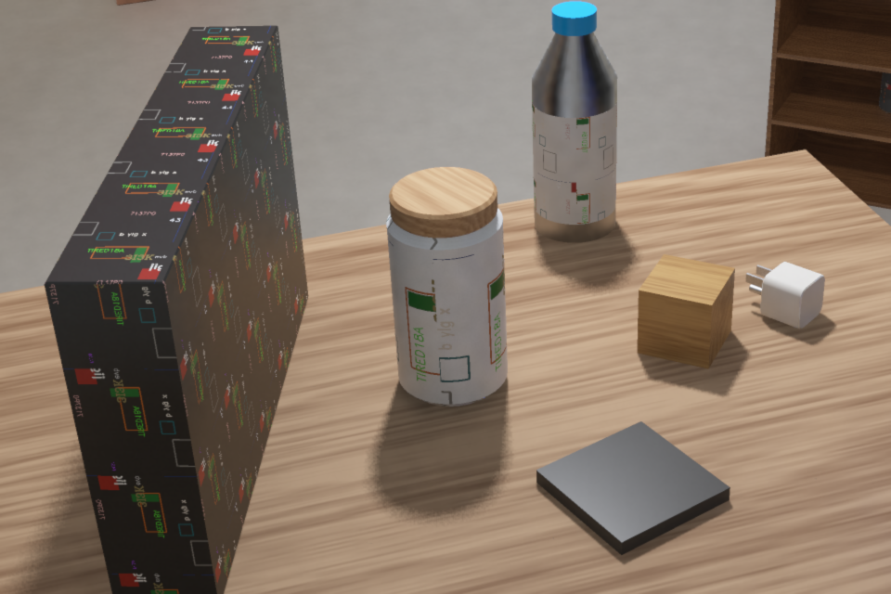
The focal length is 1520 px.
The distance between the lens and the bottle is 1034 millimeters.
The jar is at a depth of 868 millimeters.
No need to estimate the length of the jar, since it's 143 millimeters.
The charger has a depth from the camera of 961 millimeters.
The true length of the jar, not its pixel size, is 143 millimeters.
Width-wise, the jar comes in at 66 millimeters.
